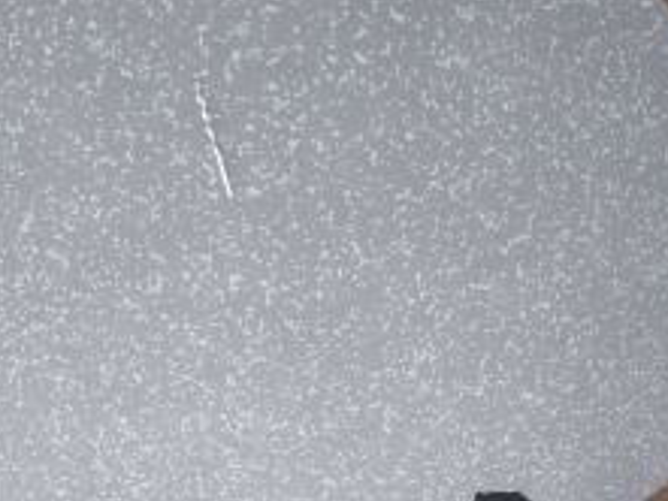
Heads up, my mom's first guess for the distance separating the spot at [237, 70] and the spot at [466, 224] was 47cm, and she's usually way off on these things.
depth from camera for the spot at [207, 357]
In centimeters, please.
36.8cm

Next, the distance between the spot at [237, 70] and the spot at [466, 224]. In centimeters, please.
14.2cm

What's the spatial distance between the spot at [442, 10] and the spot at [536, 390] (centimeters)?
23.7cm

